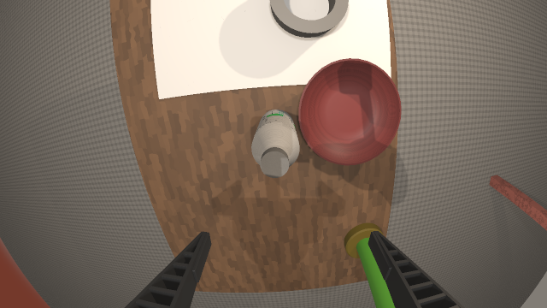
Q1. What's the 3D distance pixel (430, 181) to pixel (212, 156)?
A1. 119 cm.

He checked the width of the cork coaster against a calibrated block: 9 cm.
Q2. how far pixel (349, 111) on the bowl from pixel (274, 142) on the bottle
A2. 19 cm.

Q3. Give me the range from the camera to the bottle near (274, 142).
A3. 26 cm.

